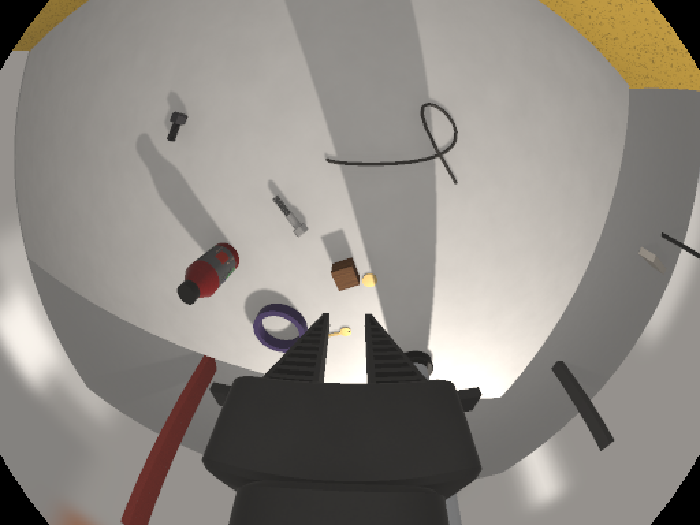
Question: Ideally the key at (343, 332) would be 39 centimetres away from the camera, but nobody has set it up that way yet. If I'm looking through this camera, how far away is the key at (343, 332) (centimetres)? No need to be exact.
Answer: 43 centimetres

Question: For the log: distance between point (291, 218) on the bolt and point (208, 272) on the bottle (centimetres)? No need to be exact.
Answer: 14 centimetres

